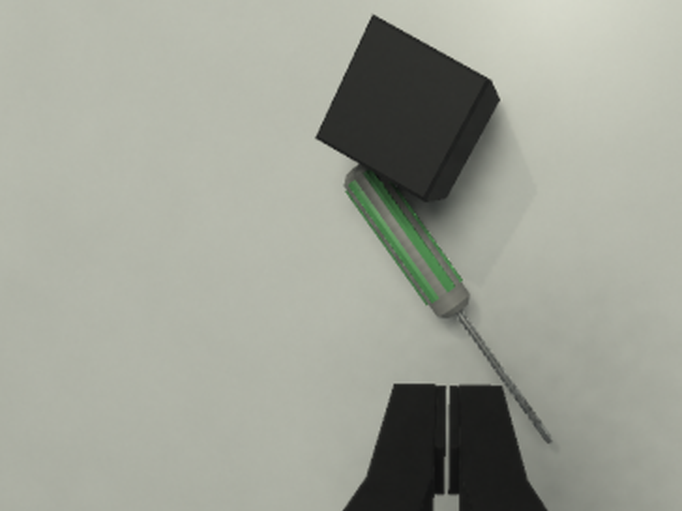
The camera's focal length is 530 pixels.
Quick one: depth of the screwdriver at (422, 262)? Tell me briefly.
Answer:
Roughly 22.8 cm.
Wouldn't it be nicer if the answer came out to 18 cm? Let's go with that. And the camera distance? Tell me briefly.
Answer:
Its depth is about 22.8 cm.
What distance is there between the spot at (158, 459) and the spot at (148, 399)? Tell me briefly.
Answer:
Approximately 3.6 cm.
